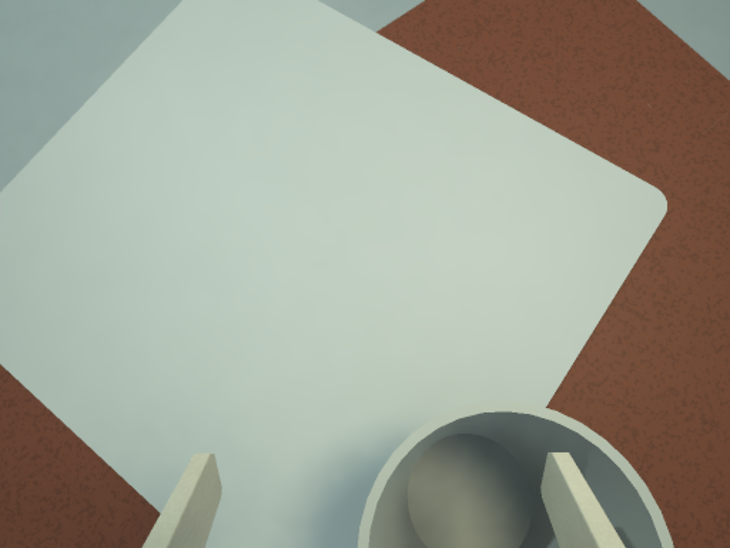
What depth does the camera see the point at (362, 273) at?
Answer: Looks like 22.5 cm.
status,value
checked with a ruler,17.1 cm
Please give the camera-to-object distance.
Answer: The camera is 17.1 cm from the point at (362, 273).
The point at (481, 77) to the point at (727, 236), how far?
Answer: I get 11.2 cm.
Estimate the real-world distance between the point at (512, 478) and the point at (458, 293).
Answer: 6.5 cm
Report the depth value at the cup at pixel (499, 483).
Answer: It's 14.7 cm away.
